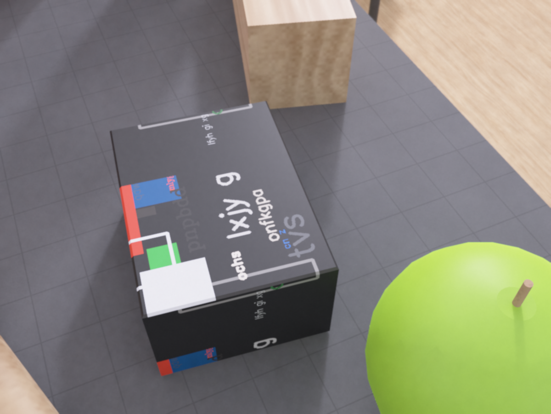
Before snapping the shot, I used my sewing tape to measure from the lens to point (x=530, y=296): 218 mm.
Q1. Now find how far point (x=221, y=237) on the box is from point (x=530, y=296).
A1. Roughly 130 mm

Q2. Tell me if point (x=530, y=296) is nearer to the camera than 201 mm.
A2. No

